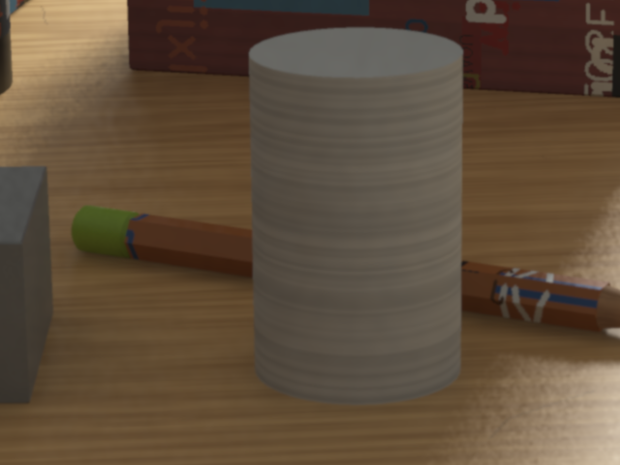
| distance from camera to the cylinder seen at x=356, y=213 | 45 cm |
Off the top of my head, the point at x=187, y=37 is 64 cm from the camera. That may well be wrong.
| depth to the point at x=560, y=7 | 66 cm |
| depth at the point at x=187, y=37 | 69 cm |
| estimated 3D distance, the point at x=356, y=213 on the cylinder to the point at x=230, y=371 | 5 cm |
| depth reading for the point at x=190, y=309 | 51 cm |
